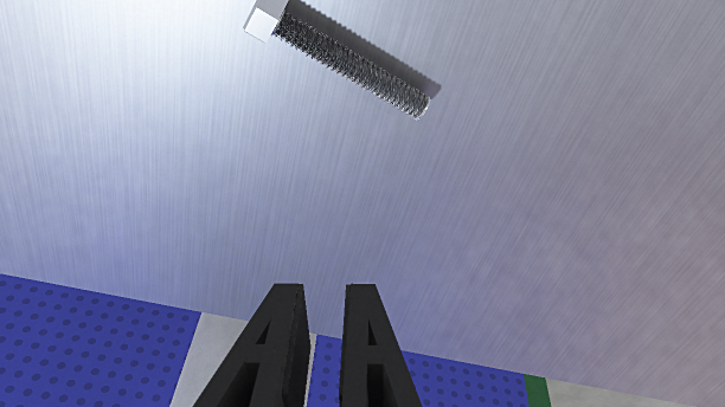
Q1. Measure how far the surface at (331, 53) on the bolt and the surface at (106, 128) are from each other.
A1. 0.102 meters

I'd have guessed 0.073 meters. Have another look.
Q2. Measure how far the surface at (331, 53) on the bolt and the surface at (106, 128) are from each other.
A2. 0.102 meters

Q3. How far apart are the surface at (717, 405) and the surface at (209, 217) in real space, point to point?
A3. 0.303 meters

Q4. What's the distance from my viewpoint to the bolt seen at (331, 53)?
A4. 0.194 meters

